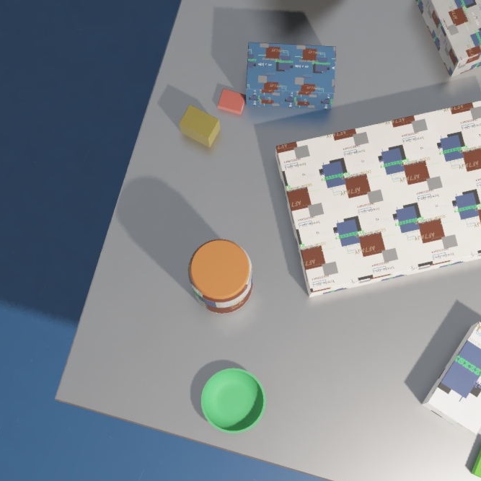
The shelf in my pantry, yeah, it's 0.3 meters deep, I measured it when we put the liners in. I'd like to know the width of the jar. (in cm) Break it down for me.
Depth: about 154.8 cm
Edge pixels: (188, 276), (252, 276)
Span in the image = 252 - 188 = 64 px
Focal length: about 1200 px
True span = depth * span in the image / focal length = 154.8 * 64 / 1200 = 8.3 cm
